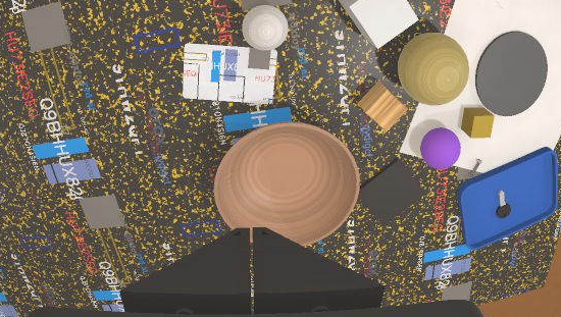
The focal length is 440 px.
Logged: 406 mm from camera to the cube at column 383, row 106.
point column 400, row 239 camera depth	519 mm
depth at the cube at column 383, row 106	406 mm
